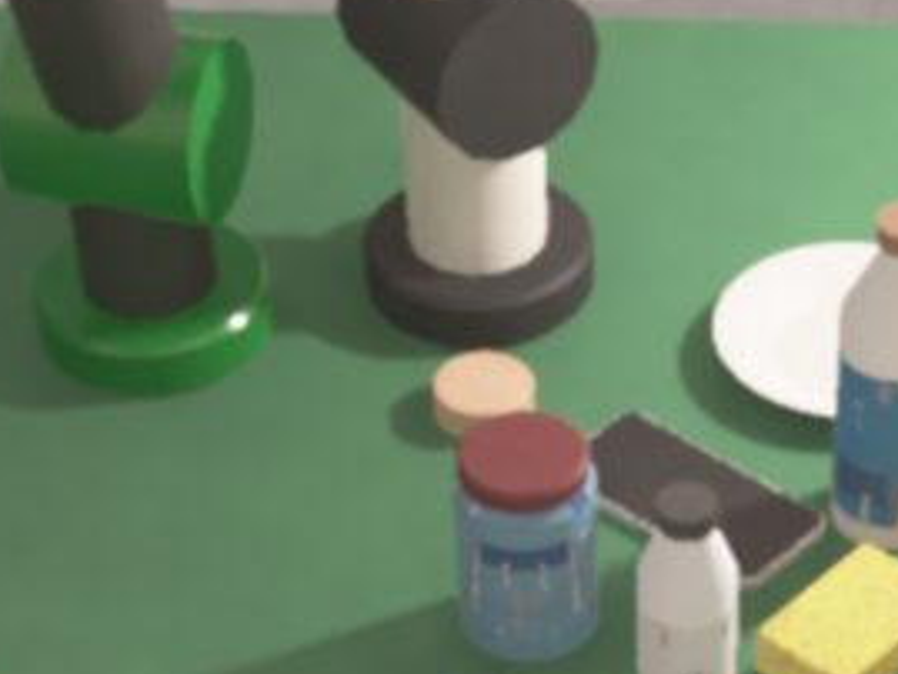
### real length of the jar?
I'd say 0.4 feet.

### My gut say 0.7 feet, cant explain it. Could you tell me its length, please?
About 0.4 feet.

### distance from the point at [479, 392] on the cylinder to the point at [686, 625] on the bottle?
approx 1 foot

